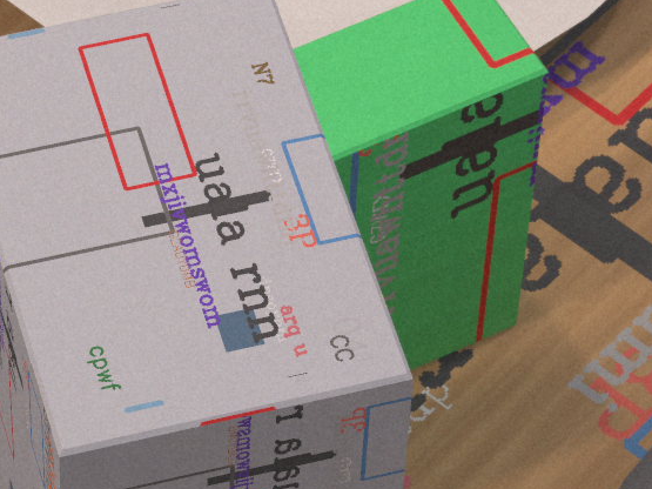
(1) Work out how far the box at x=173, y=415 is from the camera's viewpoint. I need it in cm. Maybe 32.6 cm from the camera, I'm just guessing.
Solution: Close to 63.6 cm.
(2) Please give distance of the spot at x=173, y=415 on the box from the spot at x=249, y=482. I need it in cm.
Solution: It comes to 2.4 cm.
